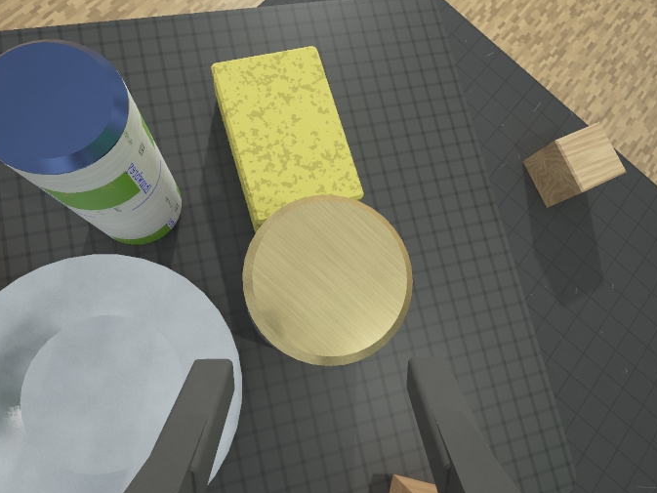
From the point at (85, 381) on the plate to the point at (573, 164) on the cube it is 34 centimetres.
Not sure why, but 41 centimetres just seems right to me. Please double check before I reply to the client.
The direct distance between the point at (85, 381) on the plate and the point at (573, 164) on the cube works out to 34 centimetres.
